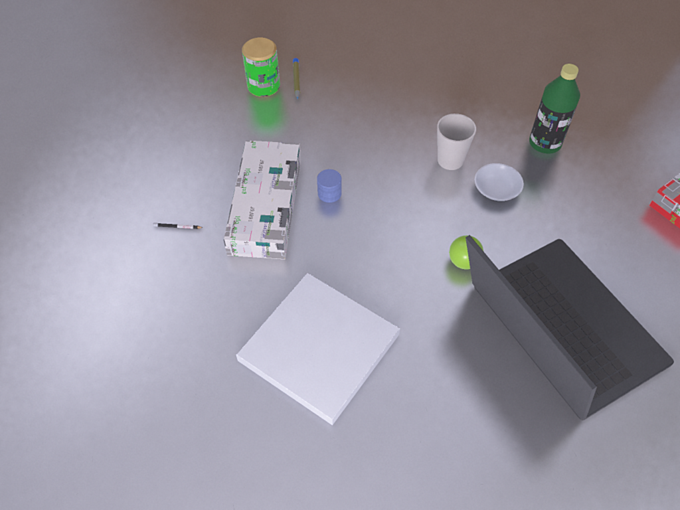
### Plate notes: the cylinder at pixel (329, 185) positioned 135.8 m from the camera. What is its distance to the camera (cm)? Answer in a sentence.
That 135.8 m doesn't fit this picture. I'd estimate 135.8 centimetres.

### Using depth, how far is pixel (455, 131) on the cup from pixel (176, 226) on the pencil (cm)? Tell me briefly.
Around 59.3 centimetres, point to point.

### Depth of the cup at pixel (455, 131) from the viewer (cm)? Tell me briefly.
142.7 centimetres.

